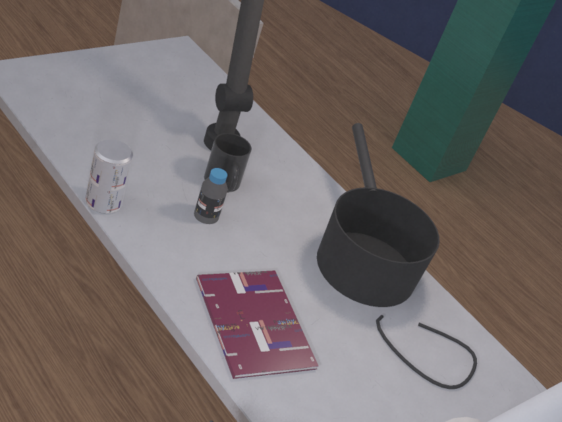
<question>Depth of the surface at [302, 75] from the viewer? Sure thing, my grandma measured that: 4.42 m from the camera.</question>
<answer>4.42 m</answer>
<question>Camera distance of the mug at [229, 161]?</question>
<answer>2.07 m</answer>
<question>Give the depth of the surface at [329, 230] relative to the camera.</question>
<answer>1.97 m</answer>
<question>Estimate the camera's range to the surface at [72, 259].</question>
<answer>3.03 m</answer>
